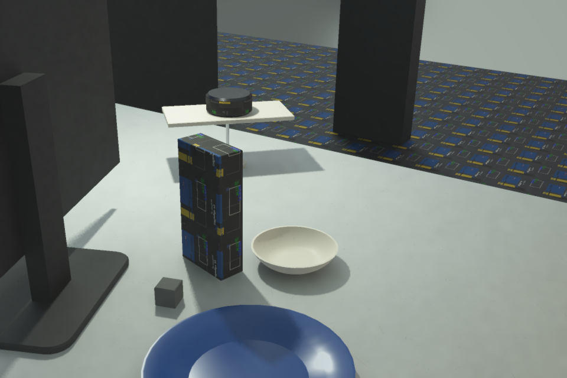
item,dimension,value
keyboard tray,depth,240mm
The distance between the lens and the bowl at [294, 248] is 929mm.
